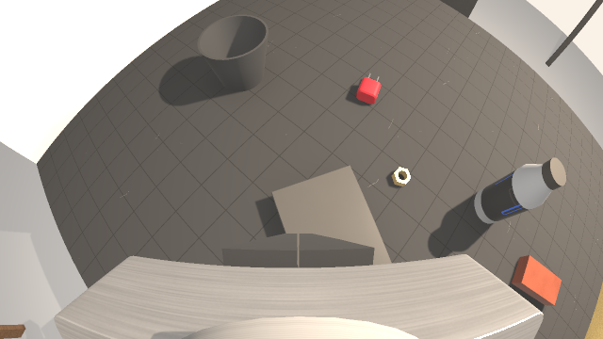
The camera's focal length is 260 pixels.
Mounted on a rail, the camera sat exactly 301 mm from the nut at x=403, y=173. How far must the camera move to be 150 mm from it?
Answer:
151 mm
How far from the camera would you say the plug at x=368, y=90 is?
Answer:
Approximately 325 mm
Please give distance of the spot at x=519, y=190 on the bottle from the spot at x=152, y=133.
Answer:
Approximately 460 mm
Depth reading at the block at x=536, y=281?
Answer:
Approximately 228 mm
